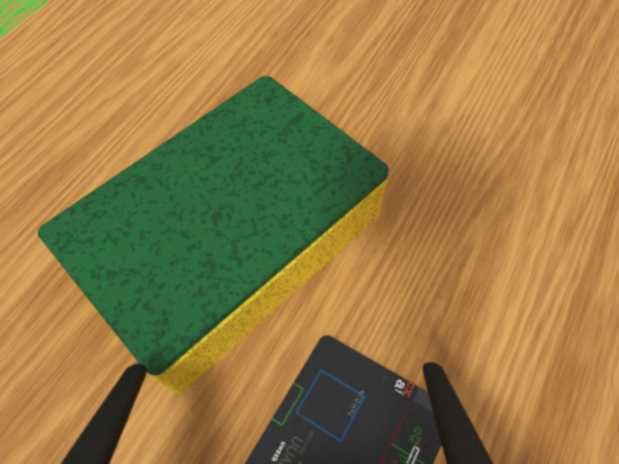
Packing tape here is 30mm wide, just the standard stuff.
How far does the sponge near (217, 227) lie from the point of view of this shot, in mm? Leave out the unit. 170
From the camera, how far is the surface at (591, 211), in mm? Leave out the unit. 210
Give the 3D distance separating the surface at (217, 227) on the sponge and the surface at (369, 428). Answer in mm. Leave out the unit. 87
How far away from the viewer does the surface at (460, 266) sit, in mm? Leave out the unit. 198
